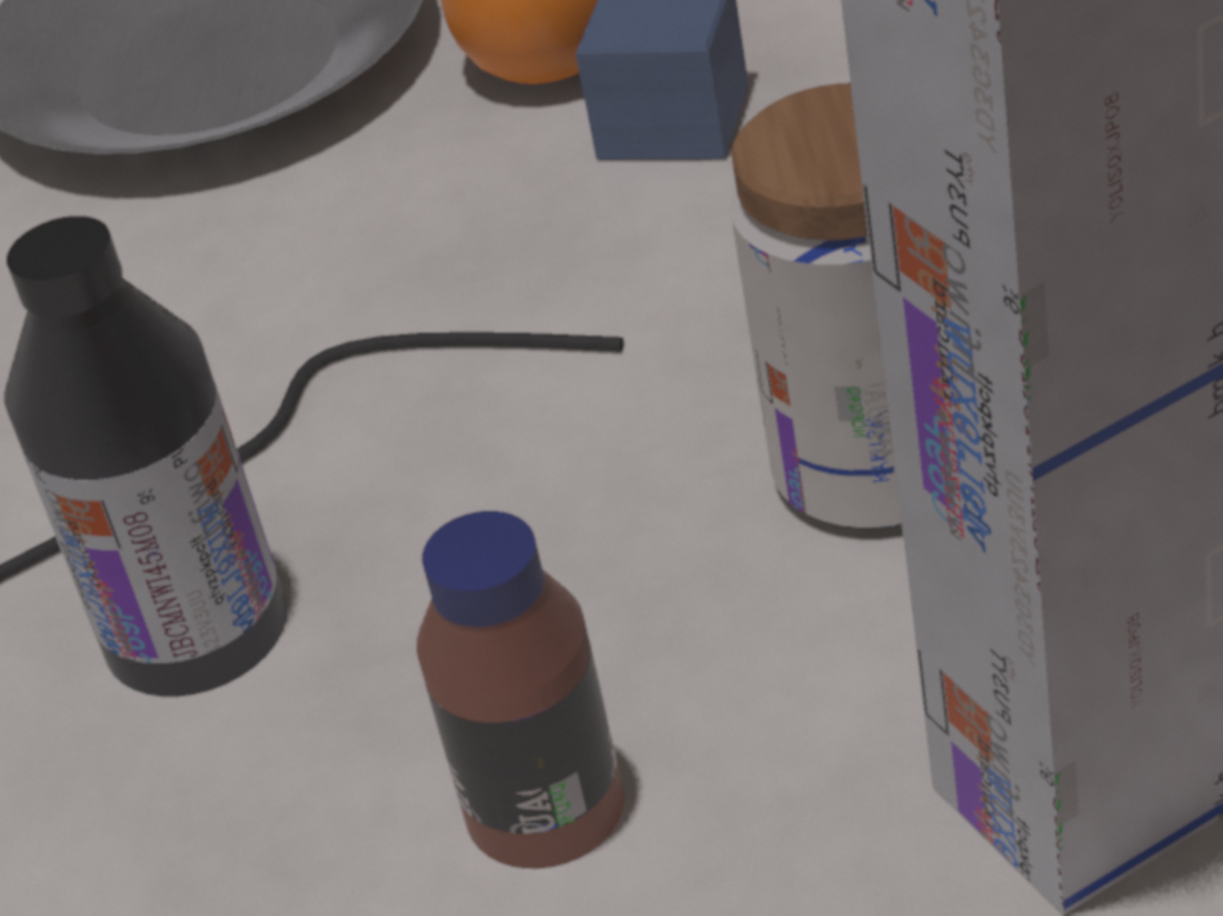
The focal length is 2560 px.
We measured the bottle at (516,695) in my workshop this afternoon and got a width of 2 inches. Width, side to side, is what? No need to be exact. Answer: 2 inches wide.
